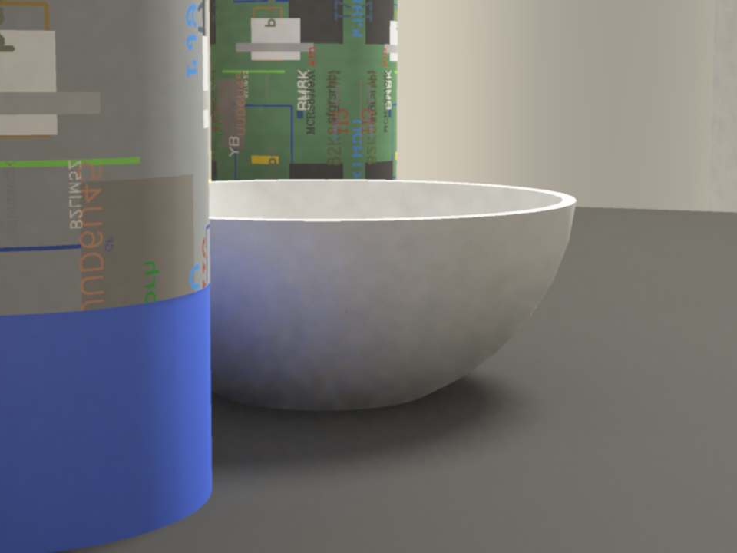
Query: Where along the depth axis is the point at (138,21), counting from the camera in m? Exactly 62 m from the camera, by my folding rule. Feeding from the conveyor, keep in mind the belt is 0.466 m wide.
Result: That 62 m doesn't fit this picture. I'd estimate 0.25 m.
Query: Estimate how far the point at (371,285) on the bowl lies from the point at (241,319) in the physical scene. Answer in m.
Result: roughly 0.03 m
